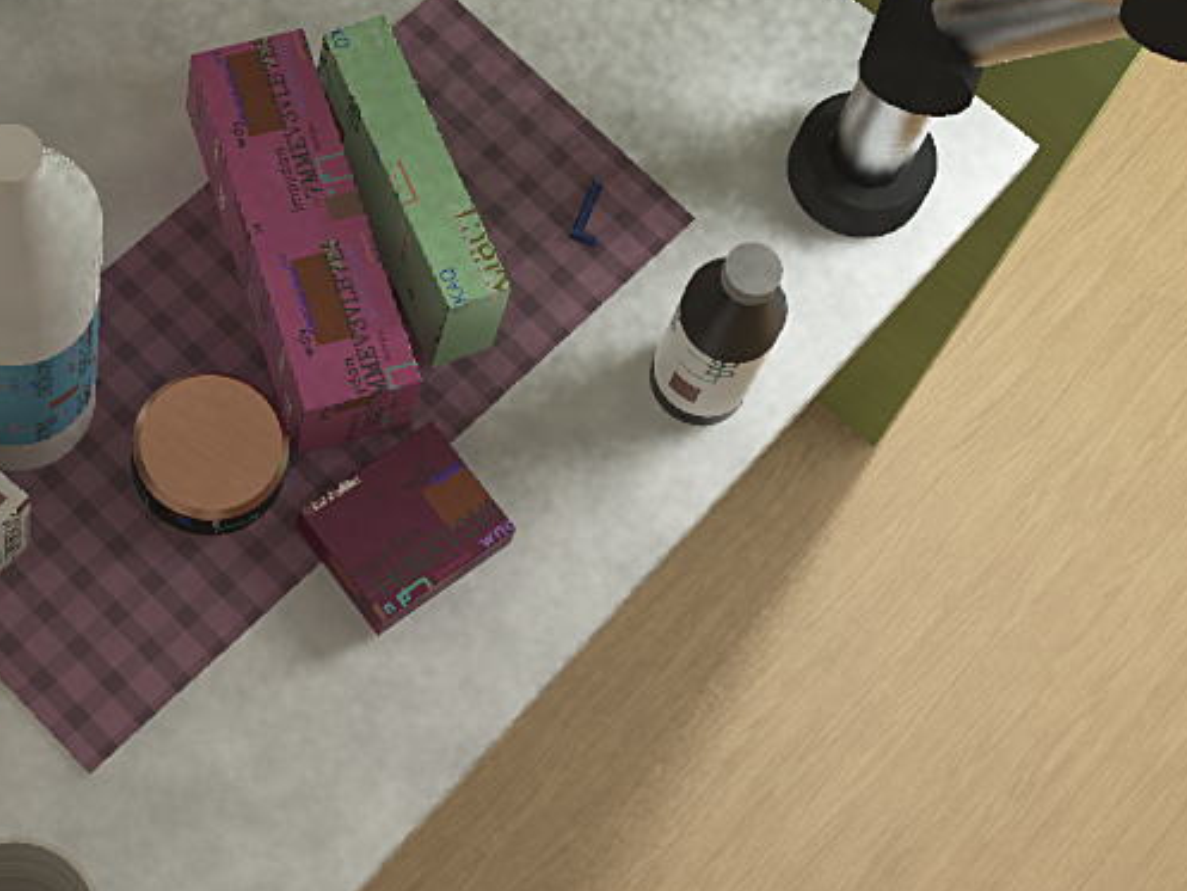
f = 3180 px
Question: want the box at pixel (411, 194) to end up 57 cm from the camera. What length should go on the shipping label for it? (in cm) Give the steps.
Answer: Depth ≈ 176.2 cm
Edge pixels: (337, 30), (481, 351)
Apparent size = √((481 − 337)² + (351 − 30)²) = 352 px
Real size = depth × apparent size ÷ focal length = 176.2 × 352 ÷ 3180 = 19.5 cm
